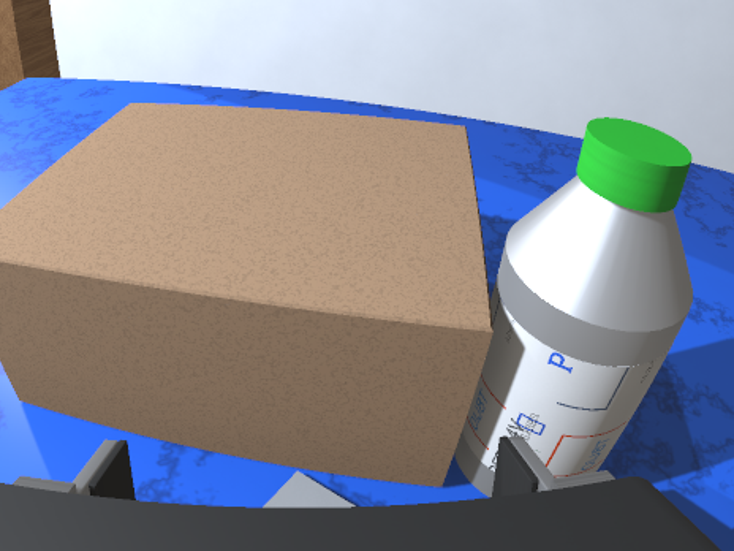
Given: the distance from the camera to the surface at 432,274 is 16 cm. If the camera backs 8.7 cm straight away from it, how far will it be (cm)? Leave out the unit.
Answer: 24.7
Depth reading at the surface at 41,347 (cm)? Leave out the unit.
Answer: 17.2
